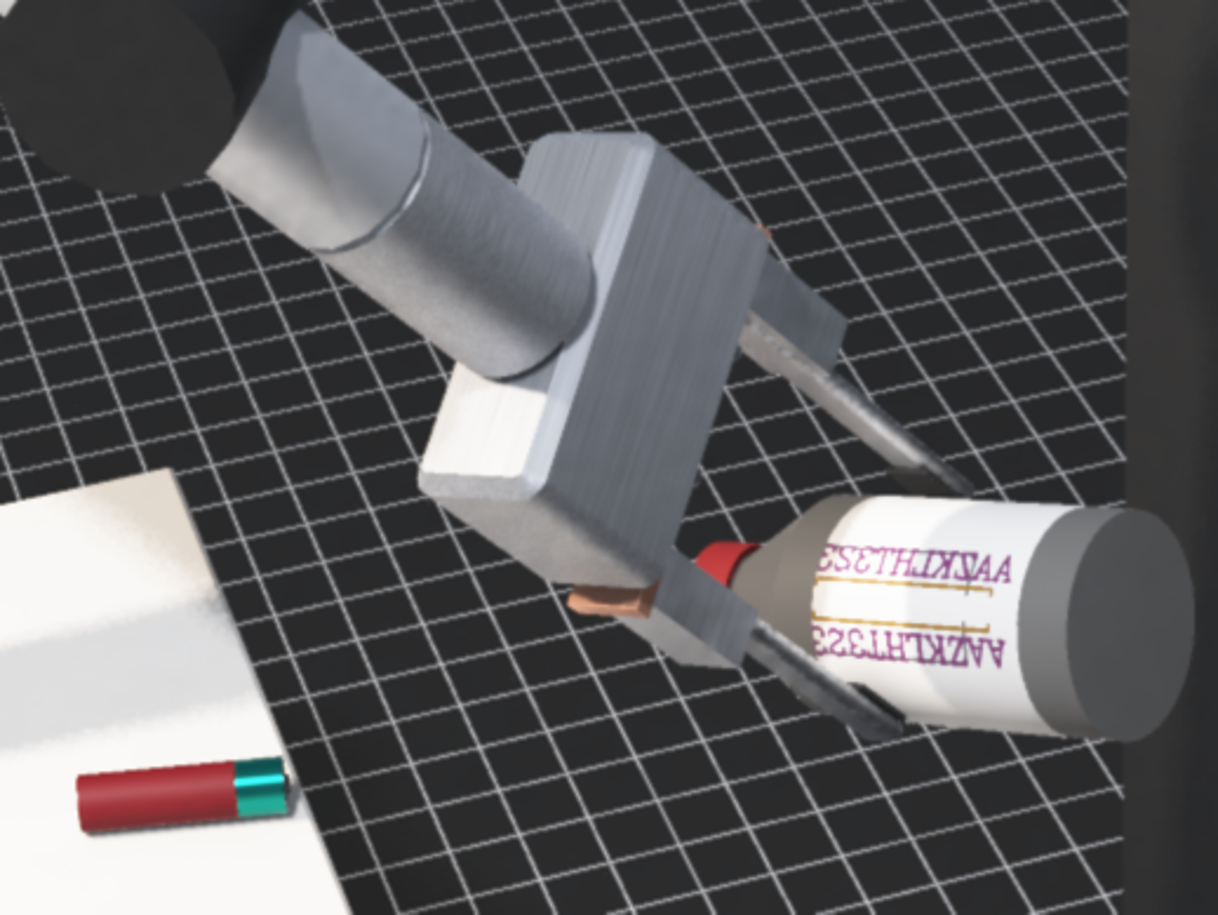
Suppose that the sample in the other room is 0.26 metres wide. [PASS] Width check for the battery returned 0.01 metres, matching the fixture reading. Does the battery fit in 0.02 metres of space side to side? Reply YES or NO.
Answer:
YES.
